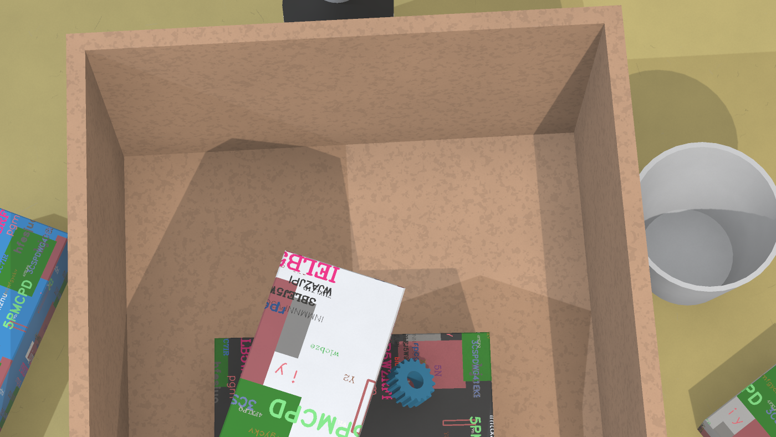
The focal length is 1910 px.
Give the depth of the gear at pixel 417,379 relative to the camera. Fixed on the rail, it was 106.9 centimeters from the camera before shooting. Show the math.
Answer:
Depth = 106.9 cm (from the question)
No estimate is needed, so the answer is 106.9 cm.
